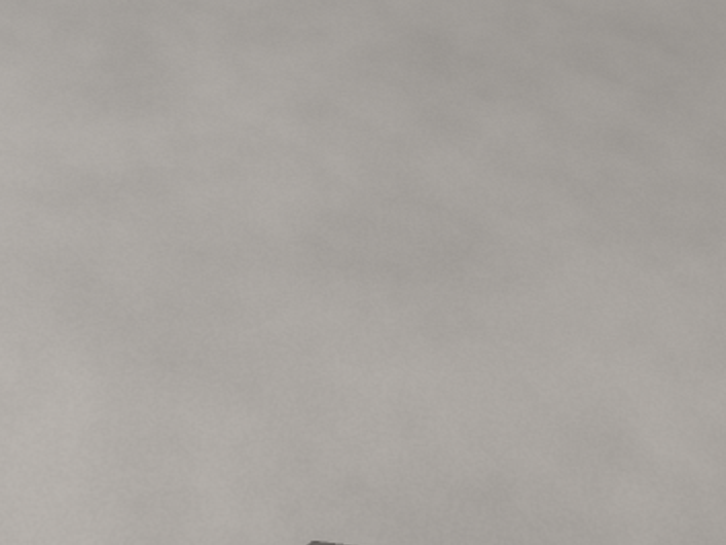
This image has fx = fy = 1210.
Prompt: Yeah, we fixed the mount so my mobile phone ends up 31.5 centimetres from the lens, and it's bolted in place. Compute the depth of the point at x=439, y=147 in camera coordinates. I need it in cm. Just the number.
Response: 29.3

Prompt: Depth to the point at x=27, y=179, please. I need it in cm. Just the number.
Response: 25.3

